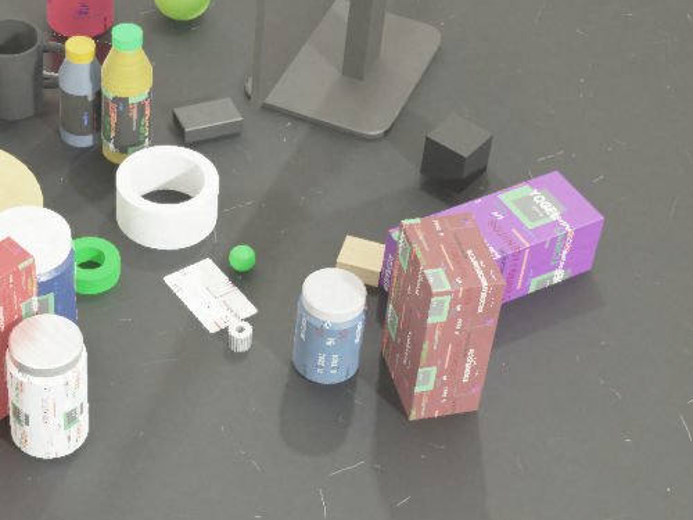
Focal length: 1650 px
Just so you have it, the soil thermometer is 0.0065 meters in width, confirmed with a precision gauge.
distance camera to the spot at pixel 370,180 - 1.7 meters
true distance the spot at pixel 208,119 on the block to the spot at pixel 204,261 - 0.2 meters
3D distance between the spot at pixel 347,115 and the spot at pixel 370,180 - 0.1 meters
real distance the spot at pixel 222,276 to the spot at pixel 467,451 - 0.3 meters
